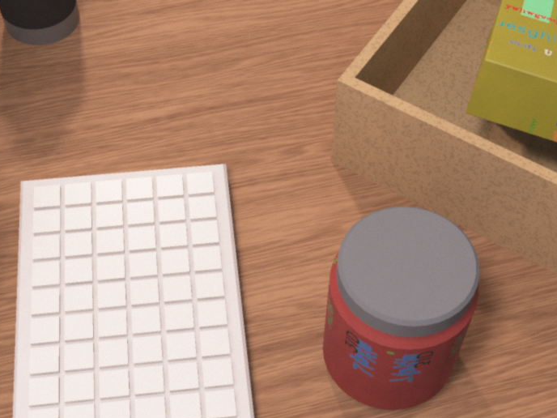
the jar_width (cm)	7.3
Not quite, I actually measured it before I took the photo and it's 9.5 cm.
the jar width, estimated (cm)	9.5
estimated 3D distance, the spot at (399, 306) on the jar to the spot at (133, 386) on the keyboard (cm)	21.1
